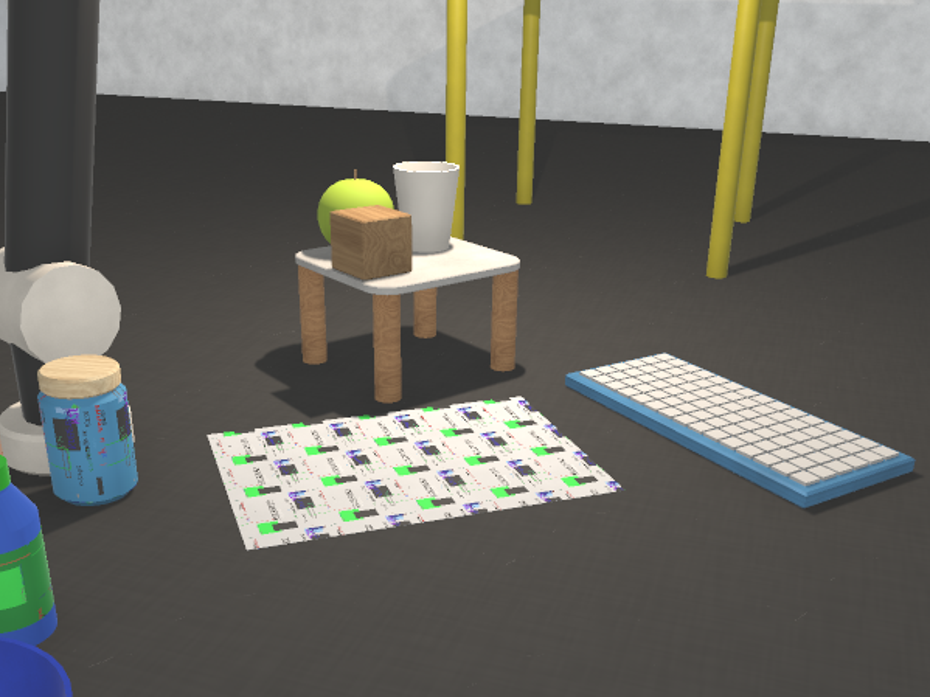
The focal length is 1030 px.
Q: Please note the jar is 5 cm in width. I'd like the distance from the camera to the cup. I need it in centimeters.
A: 83.8 cm
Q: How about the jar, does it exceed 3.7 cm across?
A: Yes
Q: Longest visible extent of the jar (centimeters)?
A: 9.1 cm
